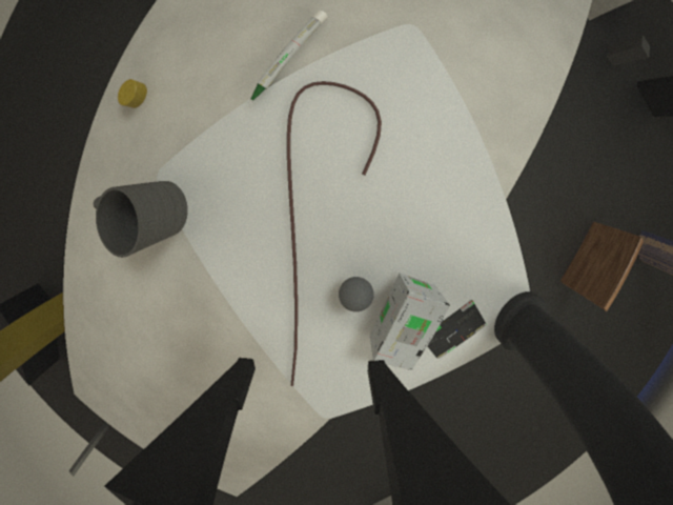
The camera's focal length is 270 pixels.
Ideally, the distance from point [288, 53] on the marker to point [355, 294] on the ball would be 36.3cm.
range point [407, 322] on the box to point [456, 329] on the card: 11.5cm.
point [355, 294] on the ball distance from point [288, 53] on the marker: 27.1cm.
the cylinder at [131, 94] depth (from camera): 23.4cm.
